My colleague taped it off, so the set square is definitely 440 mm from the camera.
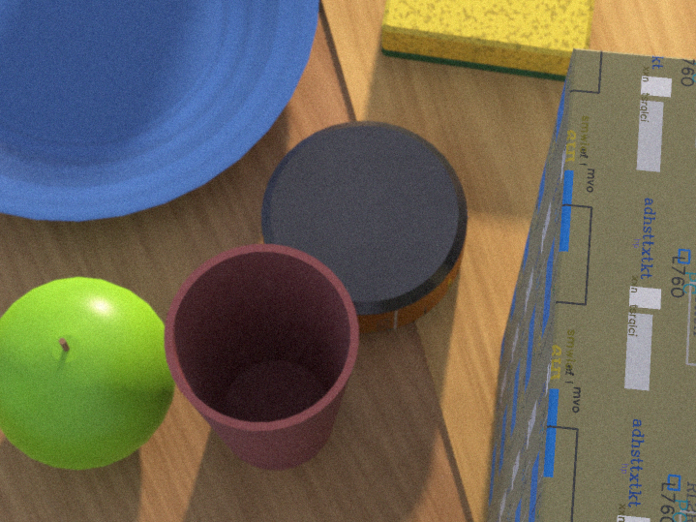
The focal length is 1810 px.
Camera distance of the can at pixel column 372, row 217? 739 mm
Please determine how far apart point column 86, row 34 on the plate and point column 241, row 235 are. 117 mm
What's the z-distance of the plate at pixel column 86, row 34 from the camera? 805 mm
